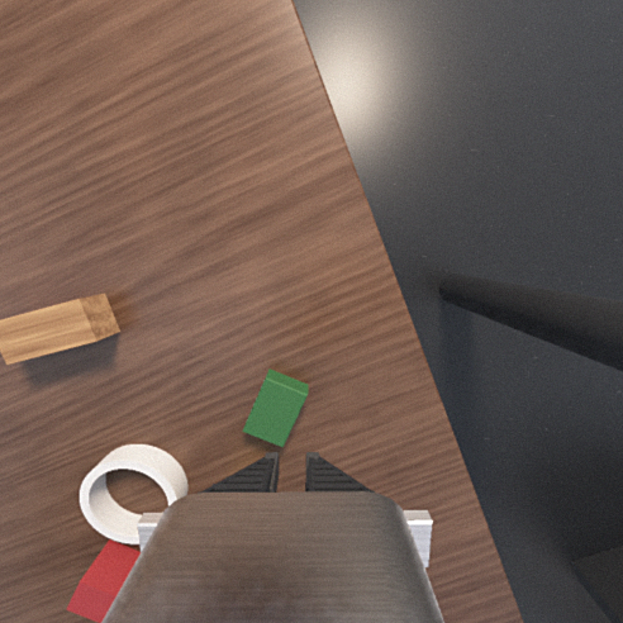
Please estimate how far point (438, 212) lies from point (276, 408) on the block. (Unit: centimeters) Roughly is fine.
80 cm
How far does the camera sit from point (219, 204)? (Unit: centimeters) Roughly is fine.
25 cm
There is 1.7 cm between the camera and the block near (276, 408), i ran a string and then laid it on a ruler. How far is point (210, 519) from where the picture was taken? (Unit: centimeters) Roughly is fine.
10 cm
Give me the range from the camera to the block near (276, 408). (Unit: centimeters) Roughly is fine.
It looks closer to 27 cm, so I'd double-check that 1.7 cm.
